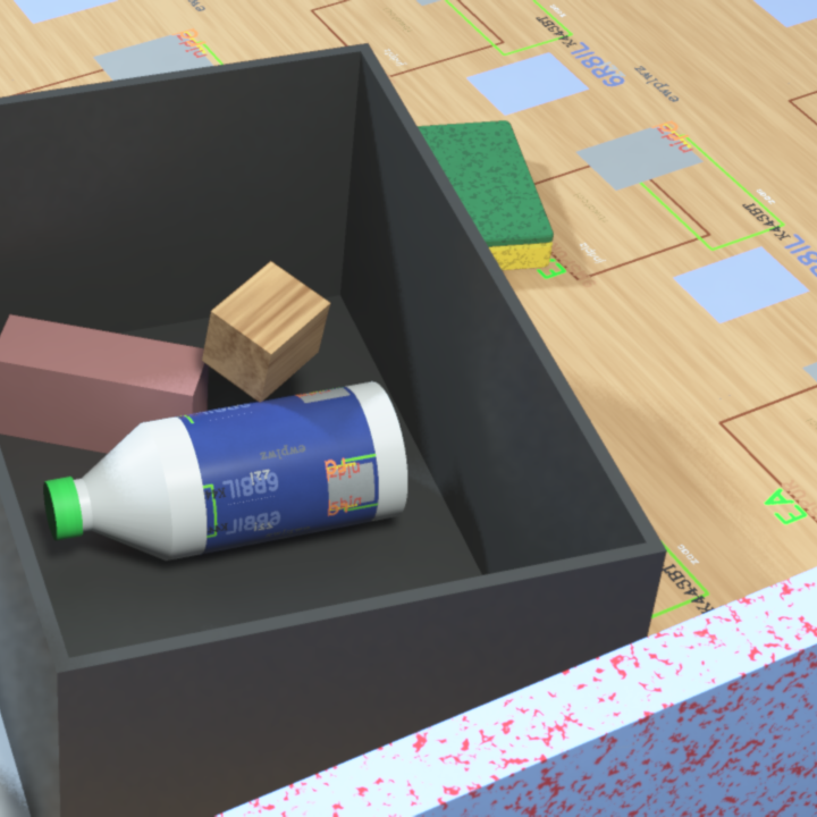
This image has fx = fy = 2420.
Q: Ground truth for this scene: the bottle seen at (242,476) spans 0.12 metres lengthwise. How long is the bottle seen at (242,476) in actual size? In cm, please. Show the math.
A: True size ~ 12.0 cm (as stated)
So the length is 12.0 cm.
